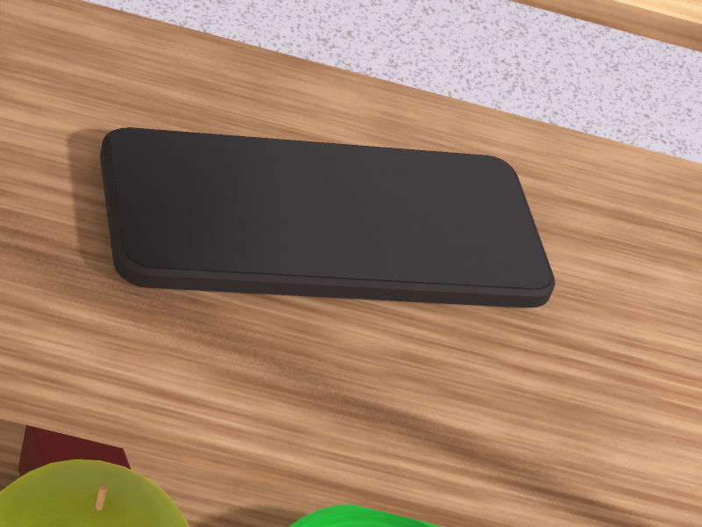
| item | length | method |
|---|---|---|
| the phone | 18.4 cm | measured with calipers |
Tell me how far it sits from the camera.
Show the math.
Real span: about 18.4 cm (your figure)
Opposite edges: (106, 205), (536, 229)
Span in the image = sqrt((536 - 106)^2 + (229 - 205)^2) = 431 px
Focal length: about 1910 px
Depth = focal length * real span / span in the image = 1910 * 18.4 / 431 = 81.5 cm
